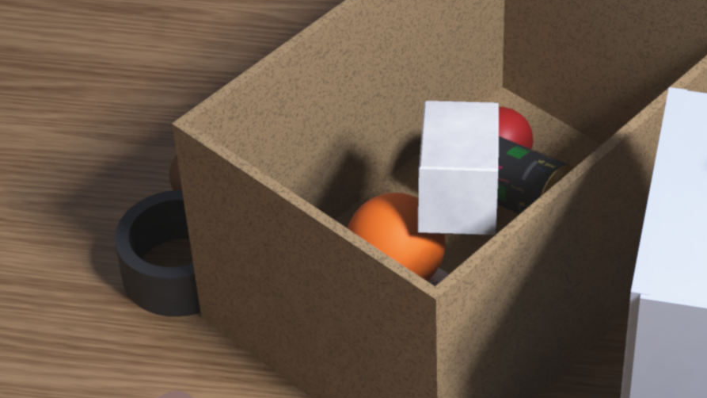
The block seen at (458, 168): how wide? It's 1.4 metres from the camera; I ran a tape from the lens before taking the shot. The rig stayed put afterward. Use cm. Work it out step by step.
Depth ≈ 140.0 cm (given)
Edges: (420, 166), (497, 169)
Size in the image = √((497 - 420)² + (169 - 166)²) = 77 px
Focal length ≈ 1900 px
Real size = depth × size in the image / focal length = 140.0 × 77 / 1900 = 5.7 cm
